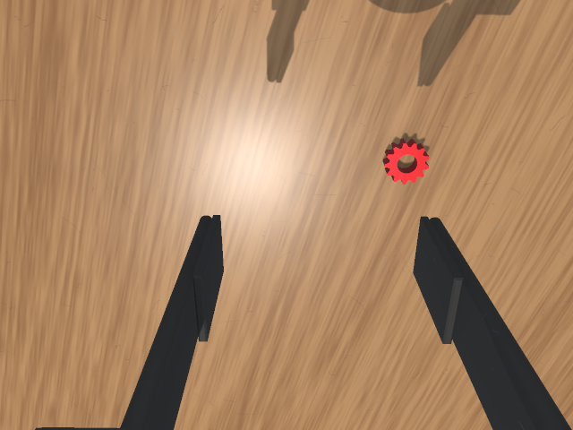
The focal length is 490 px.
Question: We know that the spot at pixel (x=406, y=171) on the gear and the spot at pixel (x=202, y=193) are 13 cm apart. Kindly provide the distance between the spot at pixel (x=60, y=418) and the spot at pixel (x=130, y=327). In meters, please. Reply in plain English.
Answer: Measured in 3D, the distance from the spot at pixel (x=60, y=418) to the spot at pixel (x=130, y=327) is 0.124 m.

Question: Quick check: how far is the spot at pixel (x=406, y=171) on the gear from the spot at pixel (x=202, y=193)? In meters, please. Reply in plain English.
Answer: The straight-line distance between the spot at pixel (x=406, y=171) on the gear and the spot at pixel (x=202, y=193) is 0.13 m.

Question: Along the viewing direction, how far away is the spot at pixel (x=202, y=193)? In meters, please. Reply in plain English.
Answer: The camera is separated from the spot at pixel (x=202, y=193) by 0.317 m.

